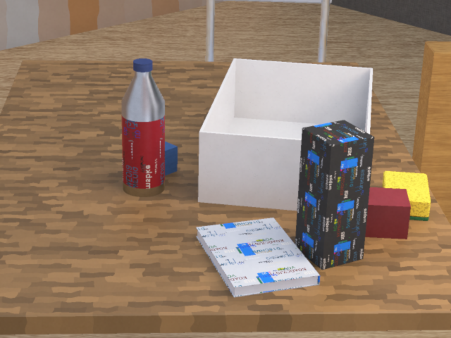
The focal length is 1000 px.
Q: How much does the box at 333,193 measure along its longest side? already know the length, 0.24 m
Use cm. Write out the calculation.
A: True span = 24.0 cm (as stated)
So the length is 24.0 cm.
